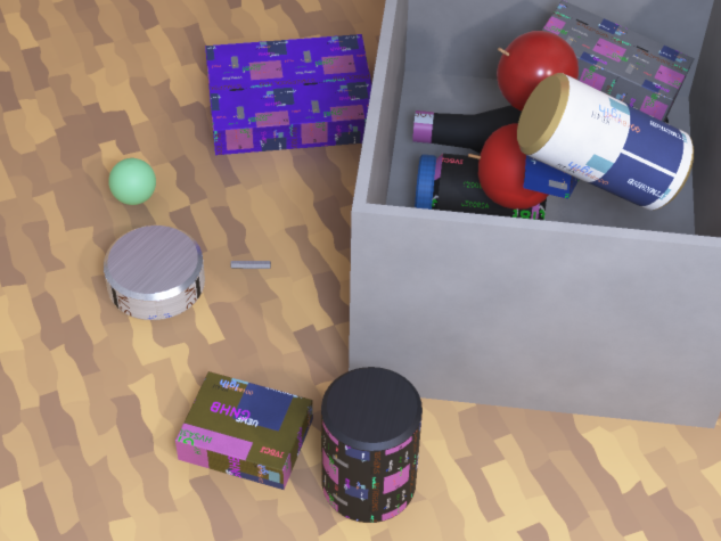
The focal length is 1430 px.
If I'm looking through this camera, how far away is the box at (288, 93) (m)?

1.359 m.

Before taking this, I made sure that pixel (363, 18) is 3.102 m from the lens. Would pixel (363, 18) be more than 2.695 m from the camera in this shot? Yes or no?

Yes.

